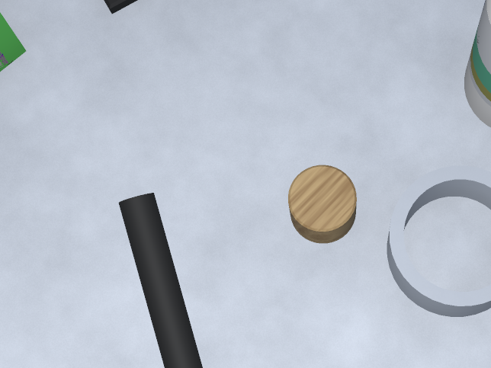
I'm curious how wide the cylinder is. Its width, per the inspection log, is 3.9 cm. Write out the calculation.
Real span = 3.9 cm (your figure)
Answer: 3.9 cm
